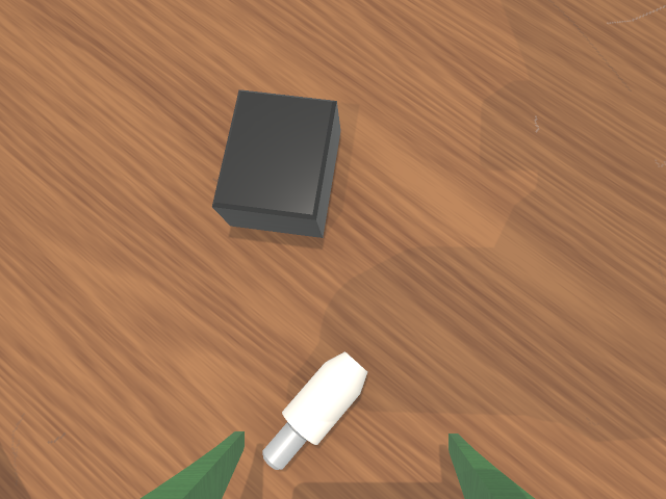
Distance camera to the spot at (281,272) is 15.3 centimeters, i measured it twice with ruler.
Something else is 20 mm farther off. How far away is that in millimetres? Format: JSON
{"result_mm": 173}
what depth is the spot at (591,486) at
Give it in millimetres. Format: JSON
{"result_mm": 130}
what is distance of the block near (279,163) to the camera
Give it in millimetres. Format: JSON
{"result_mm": 140}
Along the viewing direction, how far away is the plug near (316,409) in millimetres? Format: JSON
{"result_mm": 129}
